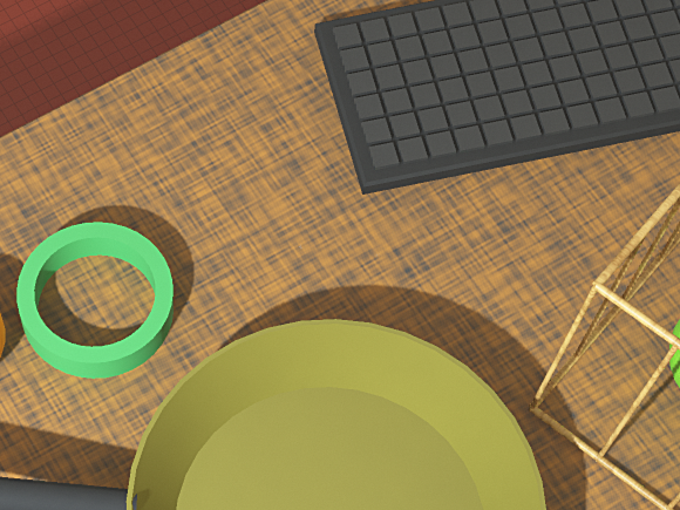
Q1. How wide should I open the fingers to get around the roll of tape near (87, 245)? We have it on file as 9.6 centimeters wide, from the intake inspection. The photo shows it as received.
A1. 9.6 centimeters

